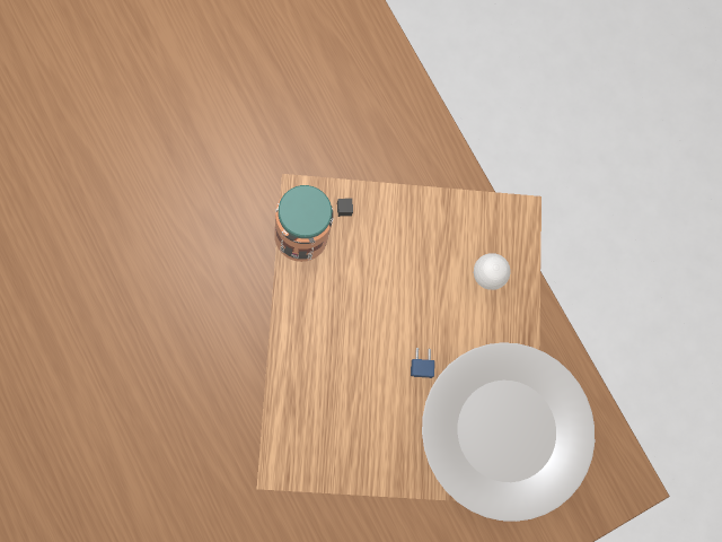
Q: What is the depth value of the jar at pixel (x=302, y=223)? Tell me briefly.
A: Roughly 1.35 meters.
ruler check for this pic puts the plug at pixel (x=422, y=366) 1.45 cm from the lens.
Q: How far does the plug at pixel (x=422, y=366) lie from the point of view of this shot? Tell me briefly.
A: Roughly 1.45 meters. The 1.45 cm figure must have the wrong number or unit.
